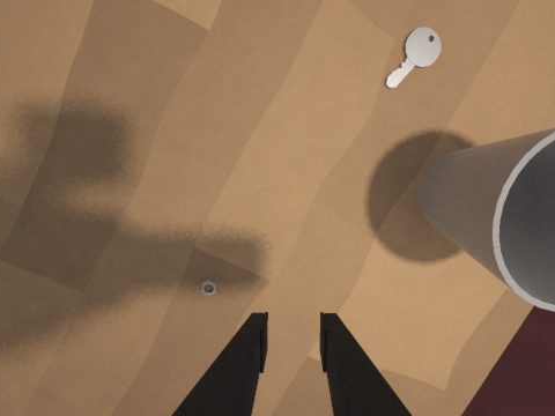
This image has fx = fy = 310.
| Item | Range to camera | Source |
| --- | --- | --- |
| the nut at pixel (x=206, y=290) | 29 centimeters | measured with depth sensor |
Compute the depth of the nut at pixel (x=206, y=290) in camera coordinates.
29 centimeters
